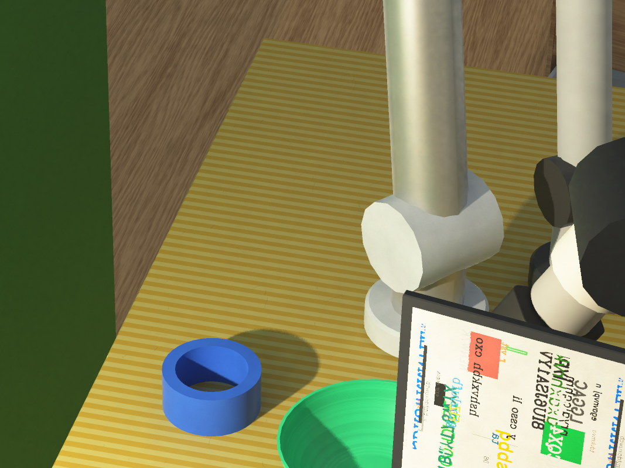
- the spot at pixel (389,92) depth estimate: 2.24 m.
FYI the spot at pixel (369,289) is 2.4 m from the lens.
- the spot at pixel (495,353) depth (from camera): 1.68 m.
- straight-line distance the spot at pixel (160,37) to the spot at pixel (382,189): 1.76 m.
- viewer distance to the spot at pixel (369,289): 2.4 m.
